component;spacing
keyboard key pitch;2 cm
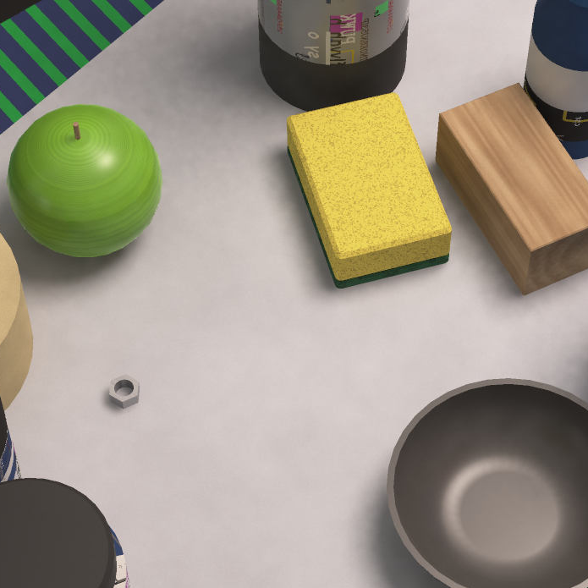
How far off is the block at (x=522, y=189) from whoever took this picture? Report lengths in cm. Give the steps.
True size ≈ 5.7 cm
Edge pixels: (473, 219), (569, 156)
Size in pixels = √((569 - 473)² + (219 - 156)²) = 115 px
Focal length ≈ 1970 px
Depth = focal length · true size / size in pixels = 1970 · 5.7 / 115 = 97.6 cm
